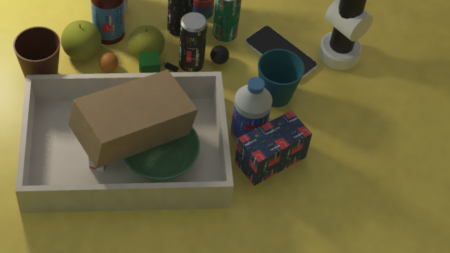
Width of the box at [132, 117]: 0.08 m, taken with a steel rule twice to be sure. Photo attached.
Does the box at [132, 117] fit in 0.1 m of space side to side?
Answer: yes
